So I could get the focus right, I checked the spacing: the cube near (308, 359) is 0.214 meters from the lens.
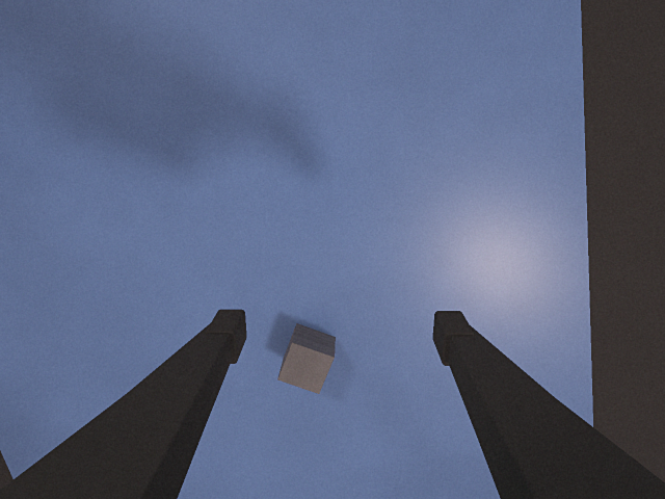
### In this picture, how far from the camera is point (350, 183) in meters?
Approx. 0.213 meters.

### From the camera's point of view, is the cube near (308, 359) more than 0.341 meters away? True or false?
False.

